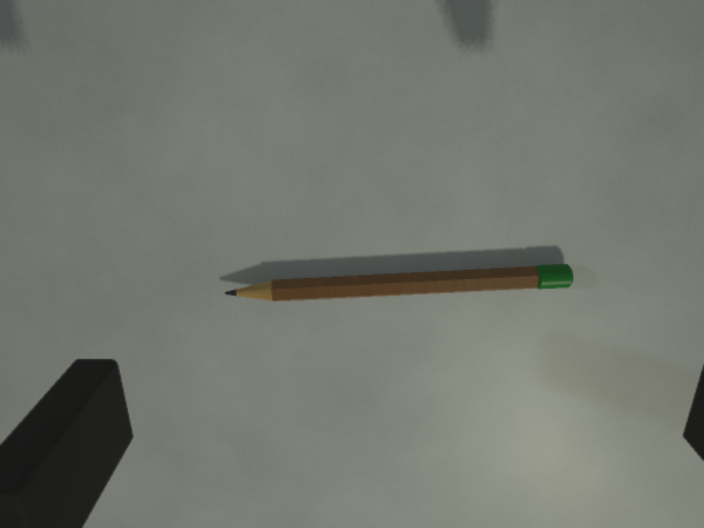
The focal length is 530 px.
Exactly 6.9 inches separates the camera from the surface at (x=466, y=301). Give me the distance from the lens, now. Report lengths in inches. The answer is 6.9 inches.
